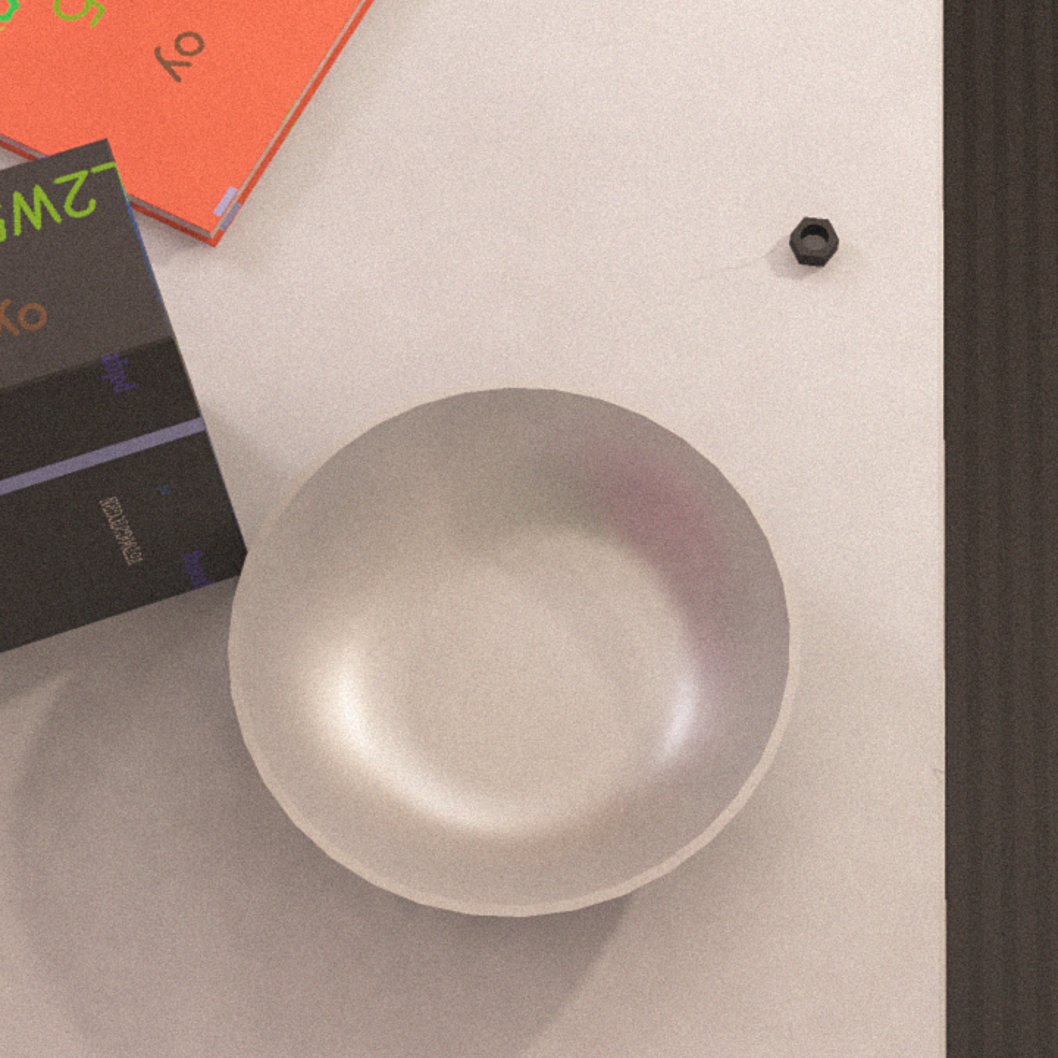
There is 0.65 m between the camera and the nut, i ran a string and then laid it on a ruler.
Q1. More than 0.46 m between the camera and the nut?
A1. yes

